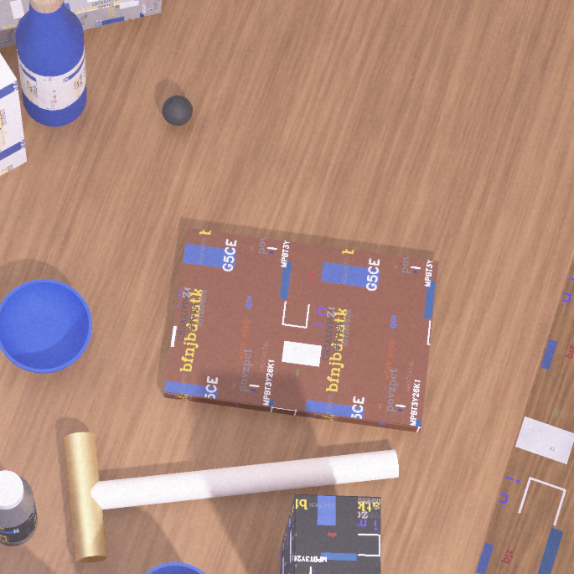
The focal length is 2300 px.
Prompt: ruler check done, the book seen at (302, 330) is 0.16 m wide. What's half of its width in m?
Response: That would be 0.08 m.

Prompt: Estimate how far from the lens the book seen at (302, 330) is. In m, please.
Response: The depth is 2.06 m.

